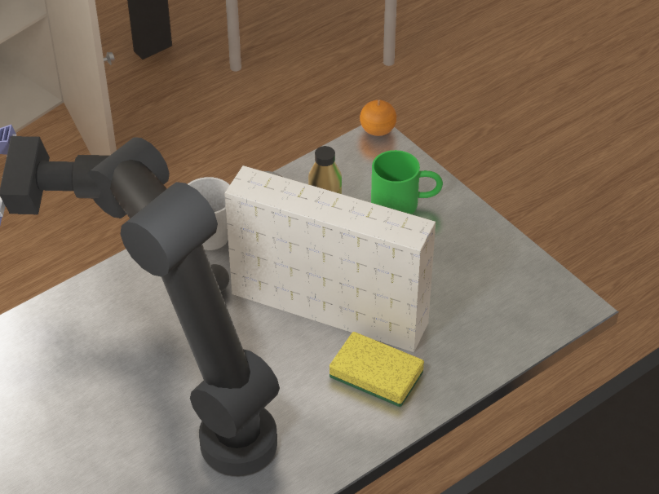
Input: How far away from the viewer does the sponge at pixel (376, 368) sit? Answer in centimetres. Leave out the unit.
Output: 205
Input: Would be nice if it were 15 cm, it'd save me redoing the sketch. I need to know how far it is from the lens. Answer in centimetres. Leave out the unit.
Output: 205
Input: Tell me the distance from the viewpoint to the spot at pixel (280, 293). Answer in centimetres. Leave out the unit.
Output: 214
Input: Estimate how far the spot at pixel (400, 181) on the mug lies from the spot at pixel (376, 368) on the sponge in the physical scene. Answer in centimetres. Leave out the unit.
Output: 33
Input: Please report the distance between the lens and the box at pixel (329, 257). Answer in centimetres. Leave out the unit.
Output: 204
